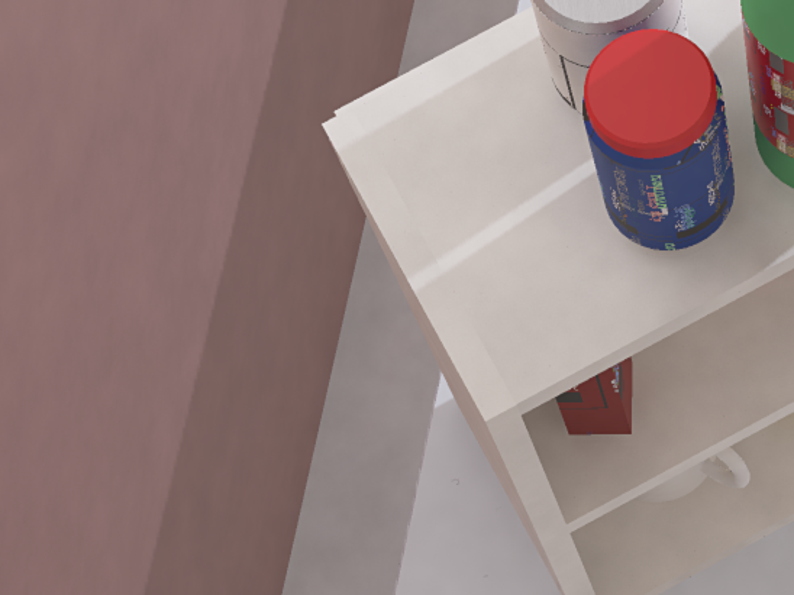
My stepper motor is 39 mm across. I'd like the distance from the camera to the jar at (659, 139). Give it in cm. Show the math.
Physical span ≈ 6.4 cm
Endpoints: (593, 153), (726, 126)
Span in the image = √((726 - 593)² + (153 - 126)²) = 136 px
Focal length ≈ 2560 px
Distance = focal length × physical span / span in the image = 2560 × 6.4 / 136 = 120.5 cm
